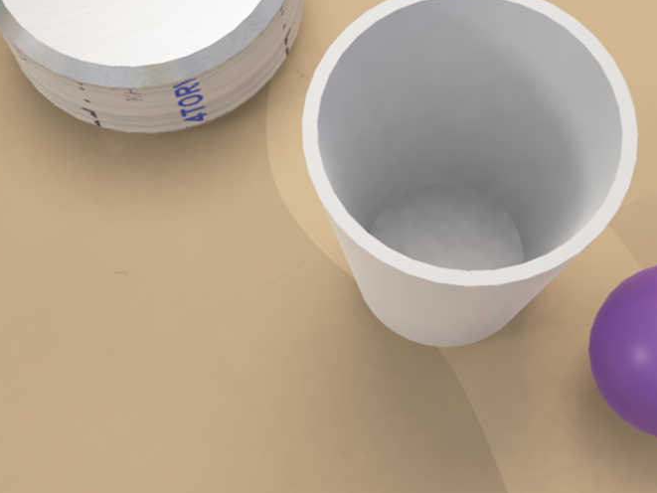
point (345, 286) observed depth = 31.8 cm
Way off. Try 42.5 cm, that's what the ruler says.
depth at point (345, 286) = 42.5 cm
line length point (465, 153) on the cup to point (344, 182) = 5.9 cm
